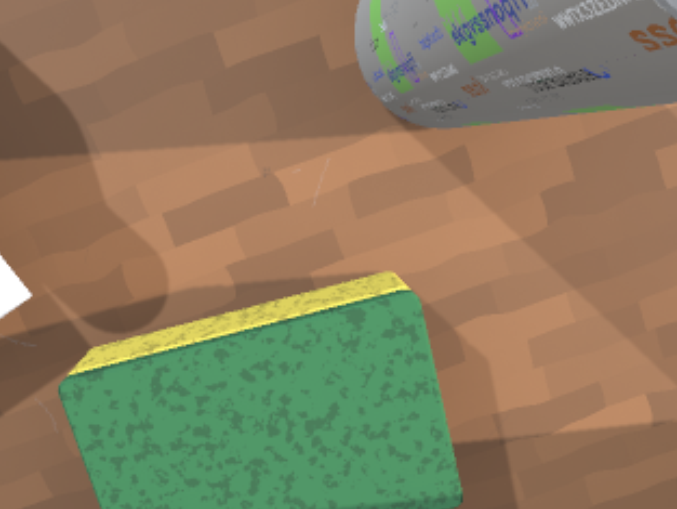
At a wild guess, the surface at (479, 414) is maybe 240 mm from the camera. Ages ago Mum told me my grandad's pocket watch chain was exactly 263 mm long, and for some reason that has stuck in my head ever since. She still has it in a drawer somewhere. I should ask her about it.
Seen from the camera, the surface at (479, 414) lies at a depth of 202 mm.
